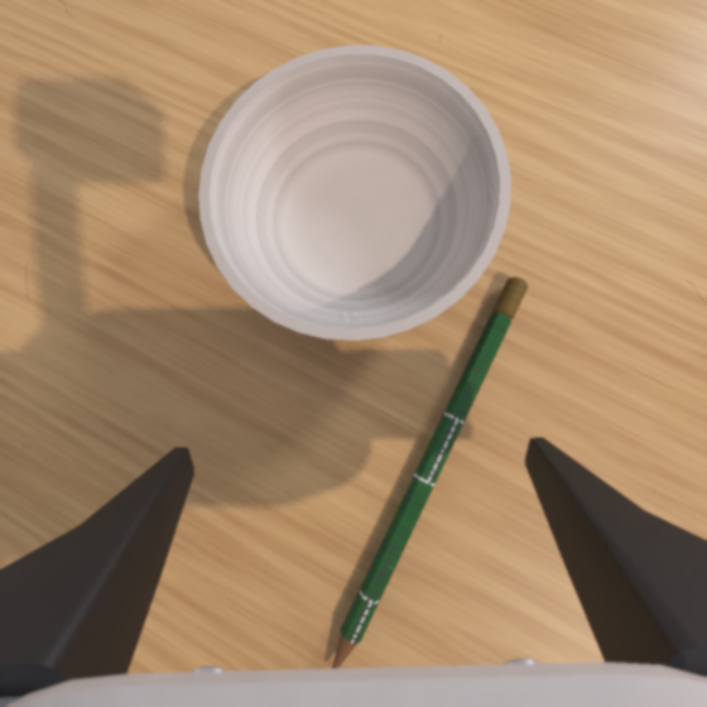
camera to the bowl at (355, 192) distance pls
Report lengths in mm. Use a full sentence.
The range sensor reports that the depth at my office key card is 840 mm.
The bowl at (355, 192) has a depth from the camera of 146 mm.

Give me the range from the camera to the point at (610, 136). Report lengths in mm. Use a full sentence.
Measured from the camera, the point at (610, 136) is 147 mm away.

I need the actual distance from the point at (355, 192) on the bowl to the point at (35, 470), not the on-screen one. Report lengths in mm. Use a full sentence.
The straight-line distance between the point at (355, 192) on the bowl and the point at (35, 470) is 143 mm.

